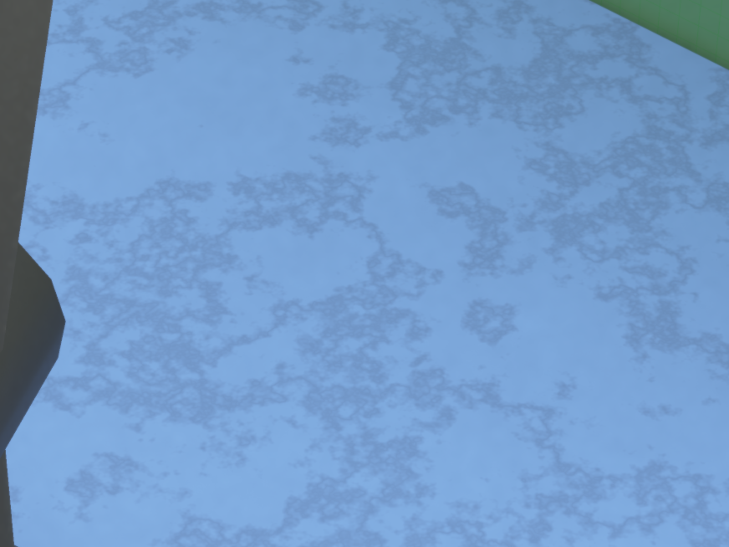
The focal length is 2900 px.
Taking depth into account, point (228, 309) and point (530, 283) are 0.17 metres apart.
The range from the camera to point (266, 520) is 1.49 metres.
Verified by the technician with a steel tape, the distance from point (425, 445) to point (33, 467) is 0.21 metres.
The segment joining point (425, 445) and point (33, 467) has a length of 0.21 metres.
